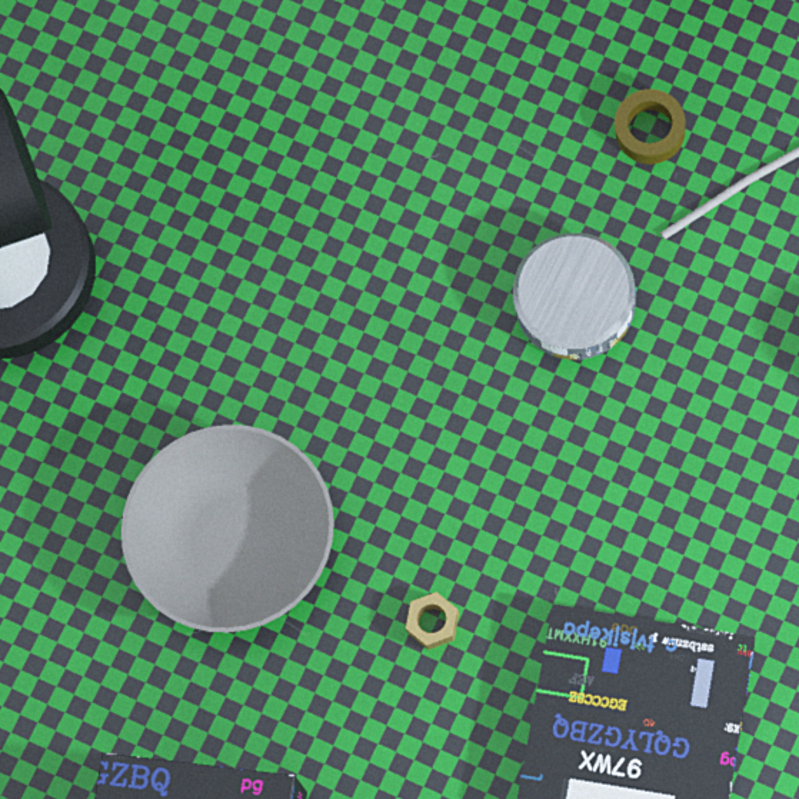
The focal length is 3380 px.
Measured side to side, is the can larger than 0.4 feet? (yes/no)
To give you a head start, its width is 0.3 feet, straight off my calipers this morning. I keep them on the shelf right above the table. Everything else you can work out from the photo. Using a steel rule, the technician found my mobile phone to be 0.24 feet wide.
no
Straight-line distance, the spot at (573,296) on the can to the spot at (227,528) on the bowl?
1 foot
